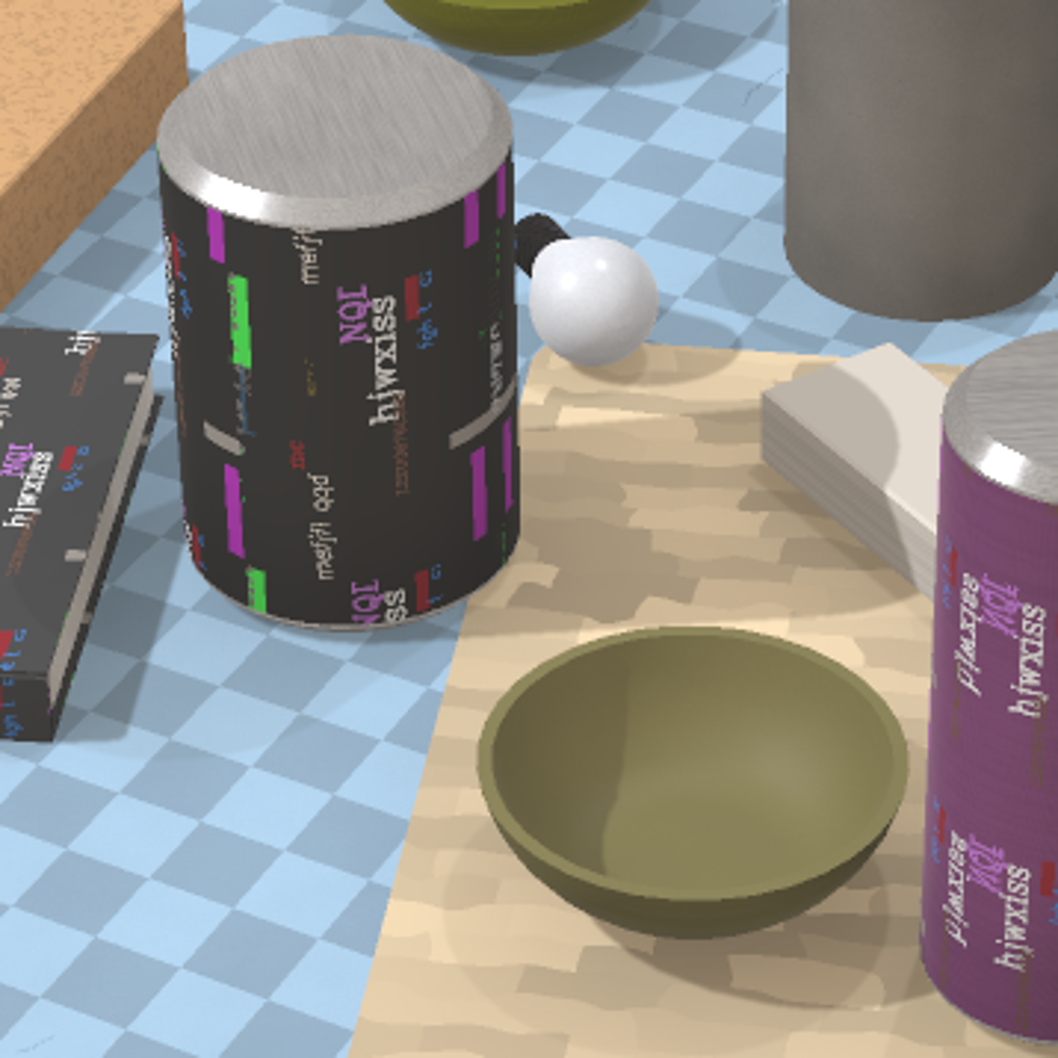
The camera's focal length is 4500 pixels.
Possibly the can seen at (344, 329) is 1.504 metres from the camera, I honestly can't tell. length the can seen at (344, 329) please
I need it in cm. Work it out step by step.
Depth ≈ 95.6 cm
Edge pixels: (333, 36), (345, 630)
Size in pixels = sqrt((345 - 333)^2 + (630 - 36)^2) = 594 px
Real size = depth * size in pixels / focal length = 95.6 * 594 / 4500 = 12.6 cm
